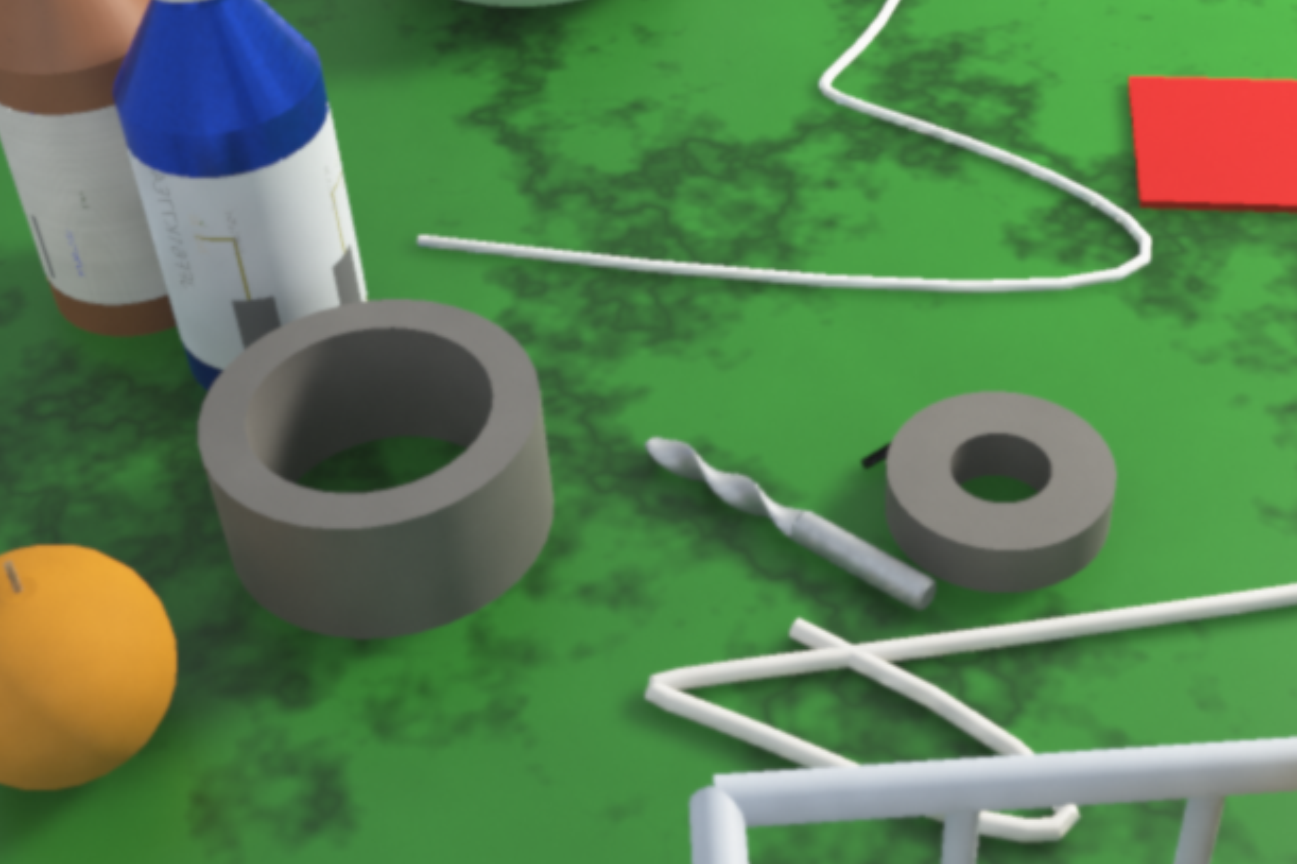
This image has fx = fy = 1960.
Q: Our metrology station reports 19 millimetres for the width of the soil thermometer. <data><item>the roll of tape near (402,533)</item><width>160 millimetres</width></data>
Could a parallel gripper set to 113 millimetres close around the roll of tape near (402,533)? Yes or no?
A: No
